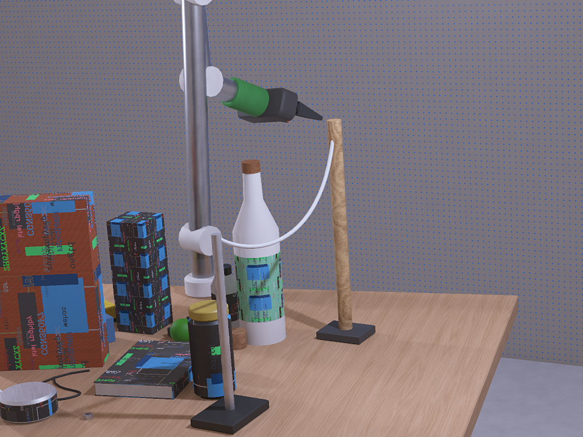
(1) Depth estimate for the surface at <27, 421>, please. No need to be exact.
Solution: 1.9 metres
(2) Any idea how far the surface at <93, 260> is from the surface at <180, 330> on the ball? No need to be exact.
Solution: 0.2 metres
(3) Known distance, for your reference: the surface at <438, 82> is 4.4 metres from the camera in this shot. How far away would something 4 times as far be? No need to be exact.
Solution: 17.6 metres
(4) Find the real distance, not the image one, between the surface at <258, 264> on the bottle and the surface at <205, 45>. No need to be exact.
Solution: 0.5 metres
